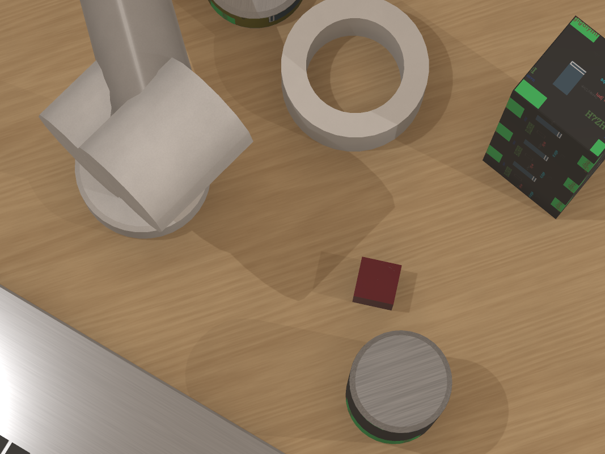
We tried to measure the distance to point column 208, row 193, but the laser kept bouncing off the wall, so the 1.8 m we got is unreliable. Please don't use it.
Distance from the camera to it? 1.53 m
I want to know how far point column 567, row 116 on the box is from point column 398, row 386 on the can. 0.23 m
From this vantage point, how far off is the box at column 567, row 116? 1.32 m
